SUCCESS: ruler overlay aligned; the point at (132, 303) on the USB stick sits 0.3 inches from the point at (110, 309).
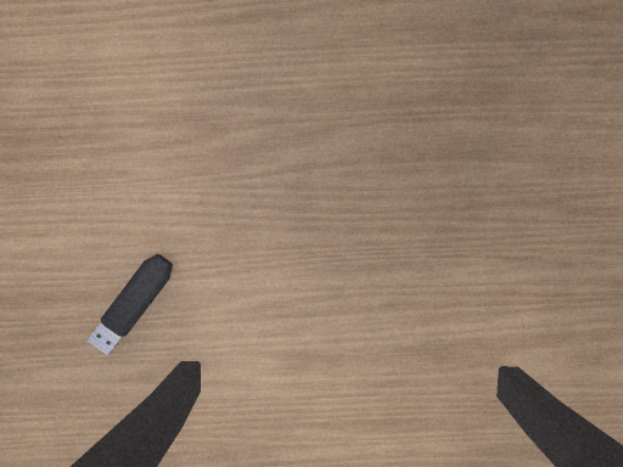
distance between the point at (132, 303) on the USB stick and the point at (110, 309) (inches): 0.3
